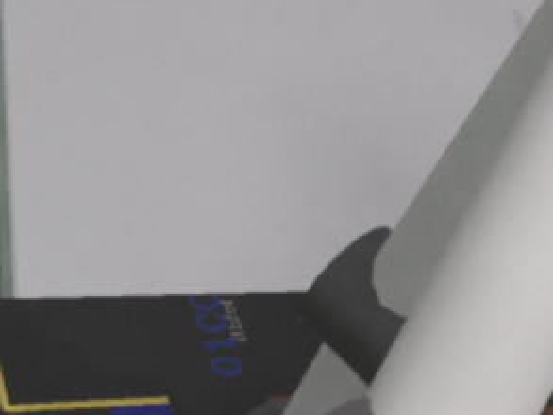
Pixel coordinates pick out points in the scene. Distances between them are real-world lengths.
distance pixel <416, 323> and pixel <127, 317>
457mm.
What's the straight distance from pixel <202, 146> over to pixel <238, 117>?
42mm.
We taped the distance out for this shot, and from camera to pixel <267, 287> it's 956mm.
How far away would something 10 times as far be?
9560mm.
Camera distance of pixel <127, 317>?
904mm.
